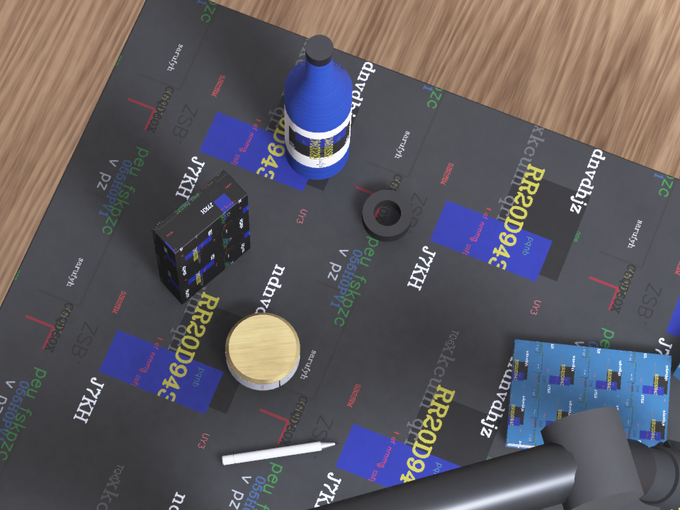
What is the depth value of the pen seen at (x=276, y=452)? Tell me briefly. Maybe 2.76m.
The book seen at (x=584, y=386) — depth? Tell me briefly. 2.79m.
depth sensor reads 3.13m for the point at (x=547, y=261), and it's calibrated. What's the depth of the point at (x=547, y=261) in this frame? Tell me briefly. Using the given value, 3.13m.
